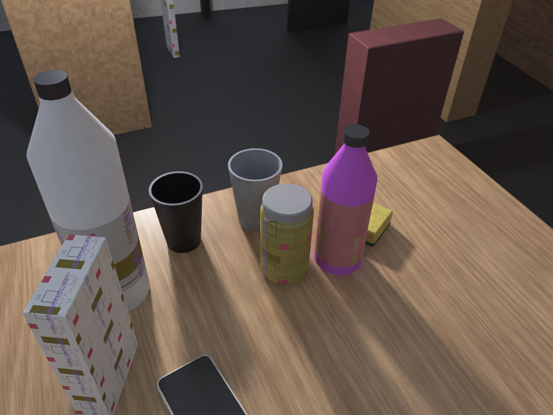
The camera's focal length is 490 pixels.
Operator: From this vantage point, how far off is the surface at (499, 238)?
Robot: about 75.1 centimeters
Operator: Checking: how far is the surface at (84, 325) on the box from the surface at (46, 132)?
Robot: about 18.6 centimeters
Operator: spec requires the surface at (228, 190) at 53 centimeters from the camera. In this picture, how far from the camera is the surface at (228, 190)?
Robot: about 82.5 centimeters
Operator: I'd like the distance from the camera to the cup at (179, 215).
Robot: about 65.6 centimeters
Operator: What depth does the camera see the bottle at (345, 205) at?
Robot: about 60.4 centimeters
